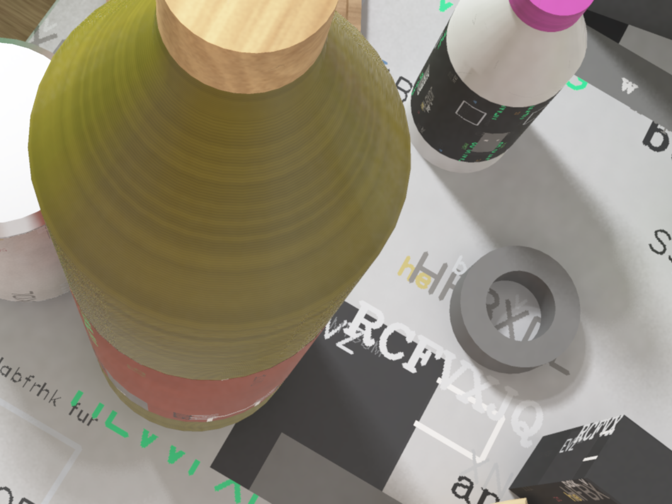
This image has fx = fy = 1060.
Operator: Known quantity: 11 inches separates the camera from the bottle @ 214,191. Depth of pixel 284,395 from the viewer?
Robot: about 25 inches
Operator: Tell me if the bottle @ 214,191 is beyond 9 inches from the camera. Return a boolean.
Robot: true
